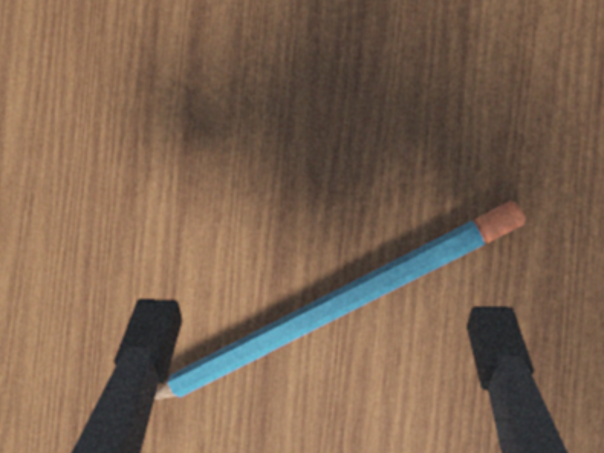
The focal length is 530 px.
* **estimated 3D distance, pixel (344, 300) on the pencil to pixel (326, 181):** 39 mm
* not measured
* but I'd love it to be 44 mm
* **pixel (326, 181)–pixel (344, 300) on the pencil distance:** 39 mm
